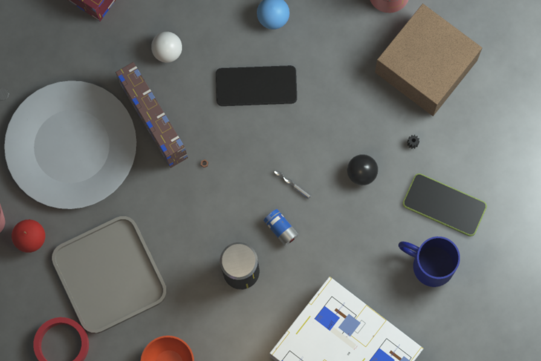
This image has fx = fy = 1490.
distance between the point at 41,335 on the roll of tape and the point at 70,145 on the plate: 0.36 m
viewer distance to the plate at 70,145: 2.74 m
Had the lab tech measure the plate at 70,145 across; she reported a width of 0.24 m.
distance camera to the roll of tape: 2.65 m
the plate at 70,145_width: 0.24 m
